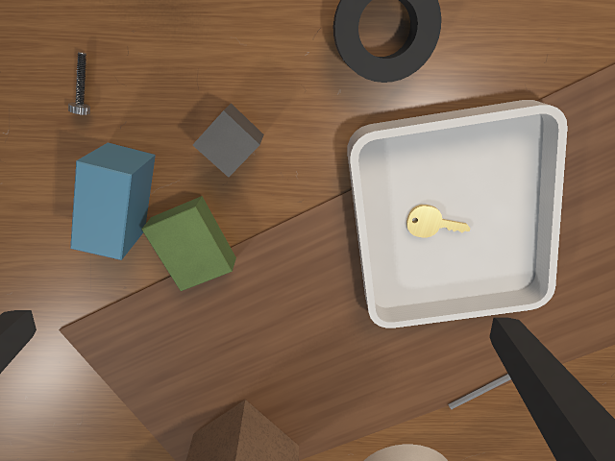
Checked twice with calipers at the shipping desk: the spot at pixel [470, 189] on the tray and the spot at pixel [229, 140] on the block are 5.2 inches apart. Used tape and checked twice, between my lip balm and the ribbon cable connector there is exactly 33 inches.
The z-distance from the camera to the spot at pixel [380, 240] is 10.3 inches.
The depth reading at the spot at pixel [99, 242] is 8.8 inches.
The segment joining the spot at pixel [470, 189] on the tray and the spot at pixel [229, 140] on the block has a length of 5.2 inches.
